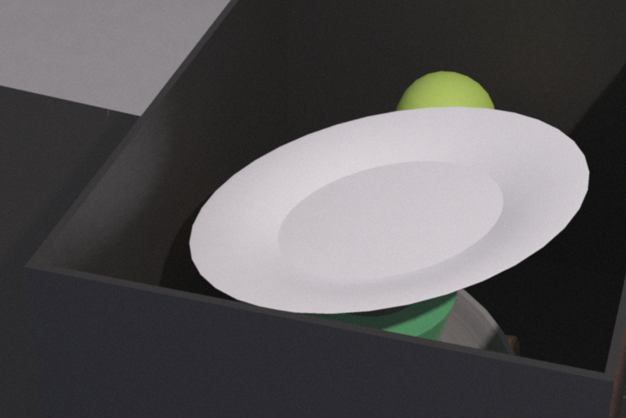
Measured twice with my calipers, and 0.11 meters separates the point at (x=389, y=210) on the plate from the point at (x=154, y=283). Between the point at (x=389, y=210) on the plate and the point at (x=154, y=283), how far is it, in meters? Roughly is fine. It comes to 0.11 meters.
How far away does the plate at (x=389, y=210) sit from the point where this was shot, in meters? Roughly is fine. Depth: 0.63 meters.
